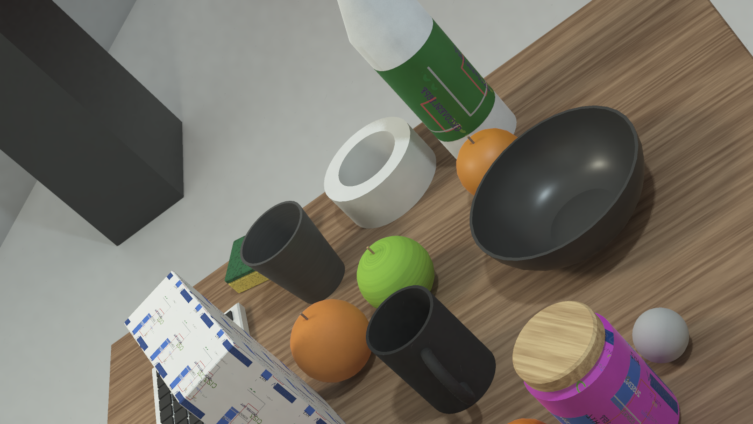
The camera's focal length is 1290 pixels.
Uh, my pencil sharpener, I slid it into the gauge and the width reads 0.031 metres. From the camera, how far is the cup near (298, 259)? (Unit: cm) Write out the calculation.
Actual size ≈ 7.2 cm
Edges: (277, 284), (314, 225)
Apparent size = sqrt((314 - 277)^2 + (284 - 225)^2) = 70 px
Distance = focal length * actual size / apparent size = 1290 * 7.2 / 70 = 132.7 cm
